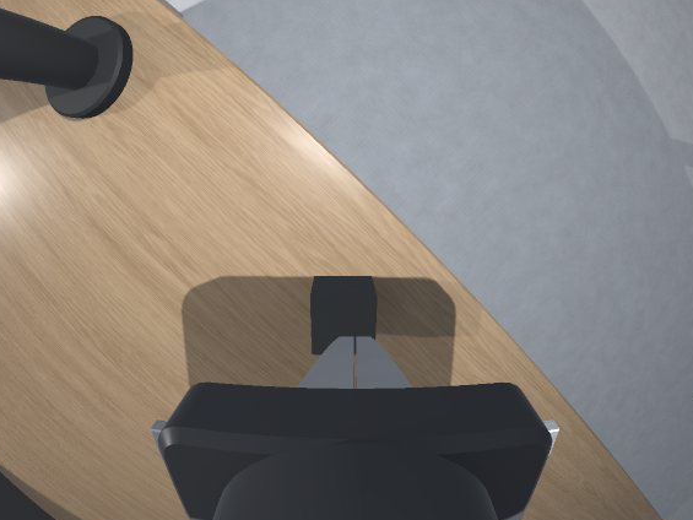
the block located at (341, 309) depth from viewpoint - 25.4 centimeters
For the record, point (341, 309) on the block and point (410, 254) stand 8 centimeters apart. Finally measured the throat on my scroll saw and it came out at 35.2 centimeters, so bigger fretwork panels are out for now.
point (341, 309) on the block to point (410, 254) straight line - 8 centimeters
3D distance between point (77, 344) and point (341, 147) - 84.6 centimeters
